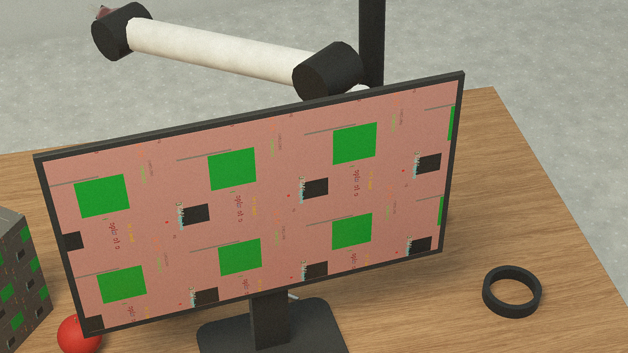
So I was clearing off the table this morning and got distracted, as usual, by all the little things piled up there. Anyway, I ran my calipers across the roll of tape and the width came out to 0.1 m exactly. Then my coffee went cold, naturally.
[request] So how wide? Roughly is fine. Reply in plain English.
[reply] 0.1 m wide.
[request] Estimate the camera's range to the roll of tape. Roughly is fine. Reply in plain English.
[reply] That's 1.6 m.
